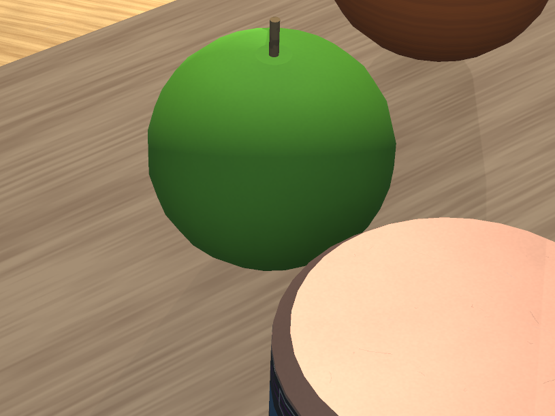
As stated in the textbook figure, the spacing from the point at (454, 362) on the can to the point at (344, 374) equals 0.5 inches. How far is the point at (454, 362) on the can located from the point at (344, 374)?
0.5 inches
